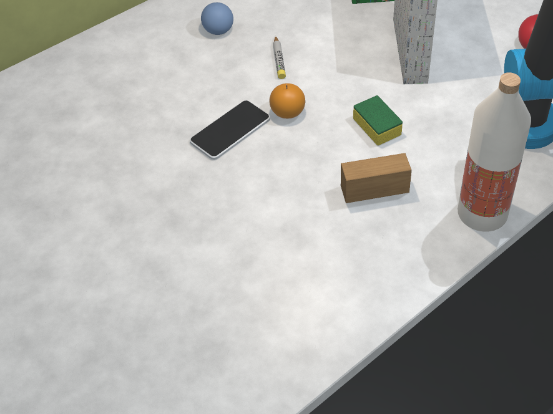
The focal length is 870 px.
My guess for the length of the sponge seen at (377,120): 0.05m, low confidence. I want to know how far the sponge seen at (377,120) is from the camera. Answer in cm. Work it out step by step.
Actual size ≈ 9.3 cm
Edge pixels: (361, 102), (394, 138)
Size in pixels = sqrt((394 - 361)^2 + (138 - 102)^2) = 49 px
Depth = focal length * actual size / size in pixels = 870 * 9.3 / 49 = 165.1 cm
